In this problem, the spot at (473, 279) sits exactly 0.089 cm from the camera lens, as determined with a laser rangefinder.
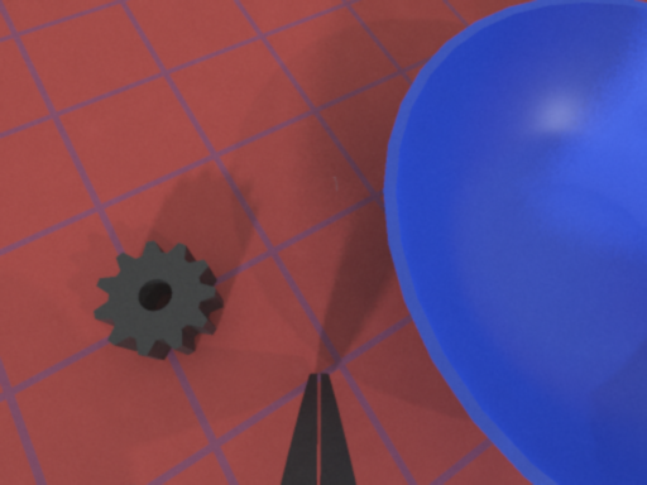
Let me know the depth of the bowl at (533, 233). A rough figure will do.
about 14 cm

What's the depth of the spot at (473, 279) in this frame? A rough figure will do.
I think there's been a mix-up: it looks like 13 cm, not 0.089 cm.

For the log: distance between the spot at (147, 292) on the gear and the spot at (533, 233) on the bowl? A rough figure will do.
about 13 cm

